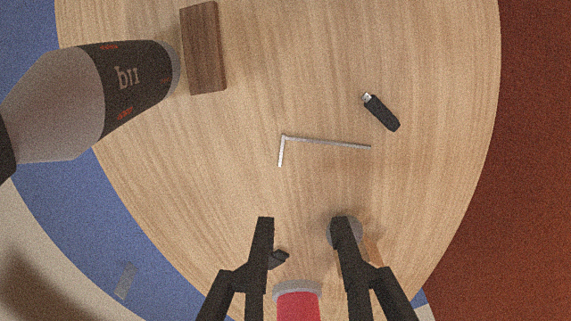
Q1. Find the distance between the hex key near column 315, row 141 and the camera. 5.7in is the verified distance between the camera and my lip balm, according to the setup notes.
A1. 7.1in

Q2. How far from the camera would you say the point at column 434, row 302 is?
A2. 25.1in

